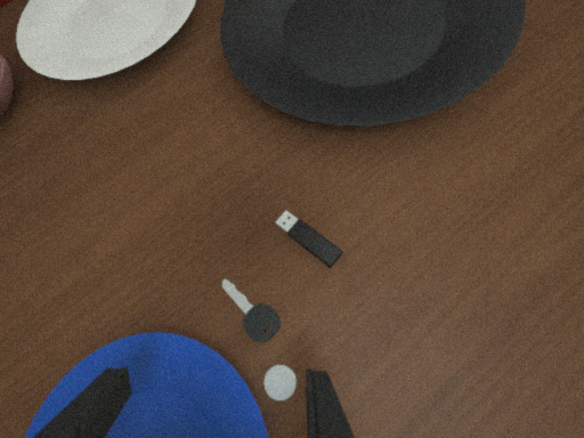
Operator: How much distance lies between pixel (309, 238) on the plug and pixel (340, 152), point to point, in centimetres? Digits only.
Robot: 7.5
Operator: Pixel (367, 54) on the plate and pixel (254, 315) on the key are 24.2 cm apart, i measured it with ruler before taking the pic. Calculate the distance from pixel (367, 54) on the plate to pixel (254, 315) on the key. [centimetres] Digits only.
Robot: 24.2
